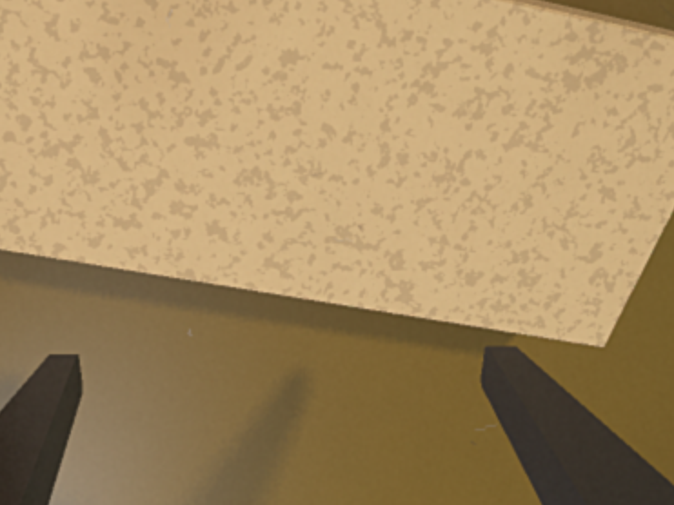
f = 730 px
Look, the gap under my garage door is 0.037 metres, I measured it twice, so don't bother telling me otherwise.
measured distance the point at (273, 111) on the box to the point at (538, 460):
0.106 metres.
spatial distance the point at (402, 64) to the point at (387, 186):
0.034 metres.
